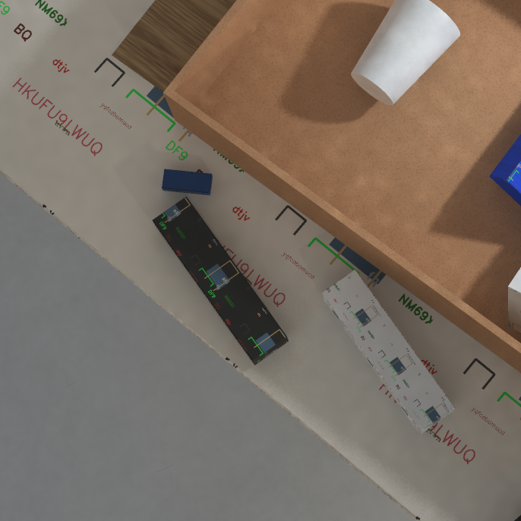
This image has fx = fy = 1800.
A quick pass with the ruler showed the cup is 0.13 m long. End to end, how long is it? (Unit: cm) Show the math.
Actual size ~ 13.0 cm, as given
No estimate is needed, so the answer is 13.0 cm.
